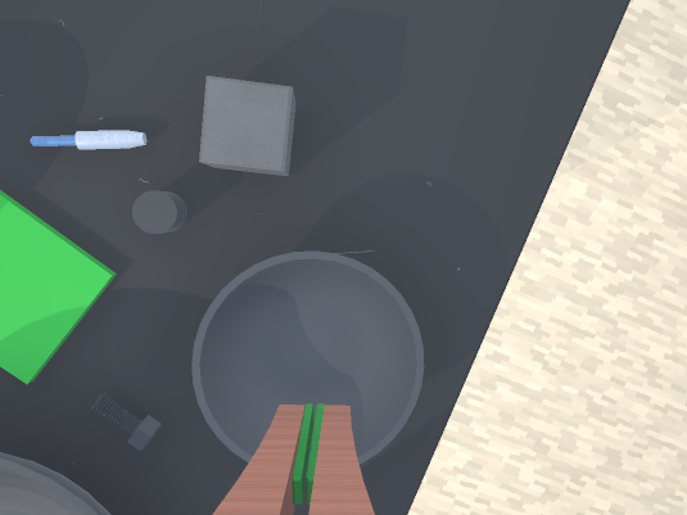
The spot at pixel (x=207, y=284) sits 21.4 cm from the camera.
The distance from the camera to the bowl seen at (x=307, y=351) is 21.5 cm.
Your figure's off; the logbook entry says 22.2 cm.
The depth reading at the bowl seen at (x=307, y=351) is 22.2 cm.
